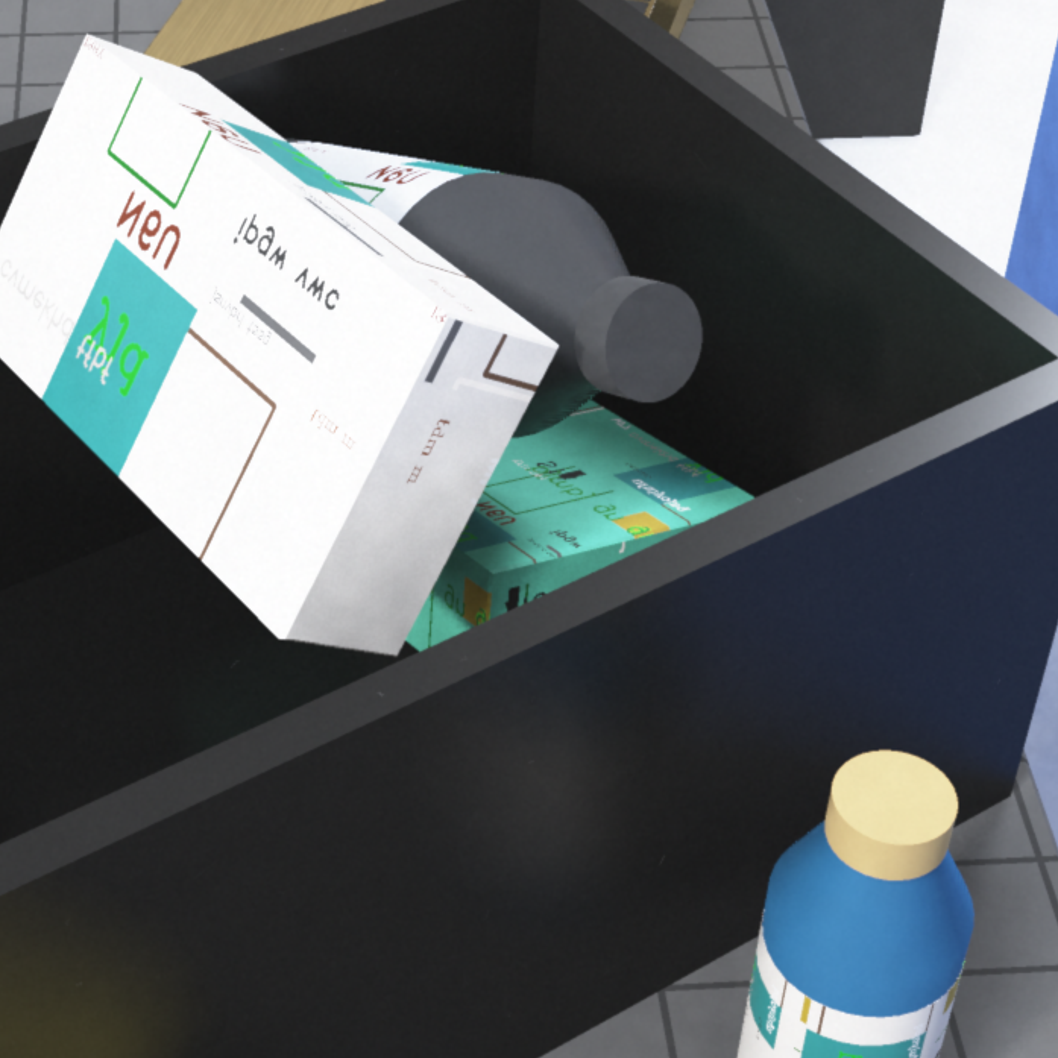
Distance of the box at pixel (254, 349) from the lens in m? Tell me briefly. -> The camera is 0.619 meters from the box at pixel (254, 349).
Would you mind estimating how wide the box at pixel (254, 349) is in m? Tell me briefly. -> roughly 0.097 meters
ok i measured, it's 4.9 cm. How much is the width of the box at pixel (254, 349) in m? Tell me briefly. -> The answer is 0.049 meters.
